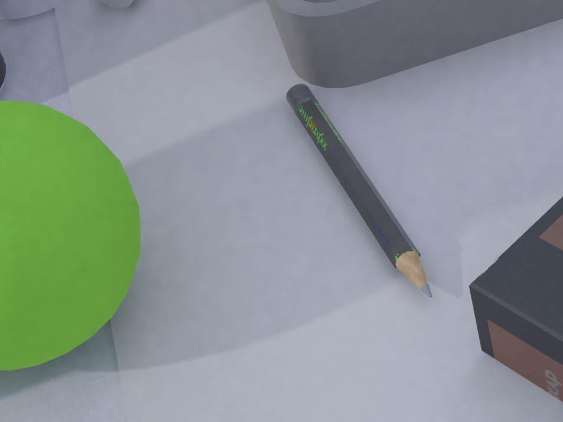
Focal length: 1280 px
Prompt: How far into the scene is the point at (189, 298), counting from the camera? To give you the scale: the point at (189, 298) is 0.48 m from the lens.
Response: Depth: 0.48 m.

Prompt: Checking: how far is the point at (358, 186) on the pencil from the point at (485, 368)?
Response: It comes to 0.094 m.

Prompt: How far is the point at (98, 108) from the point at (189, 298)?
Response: 0.13 m

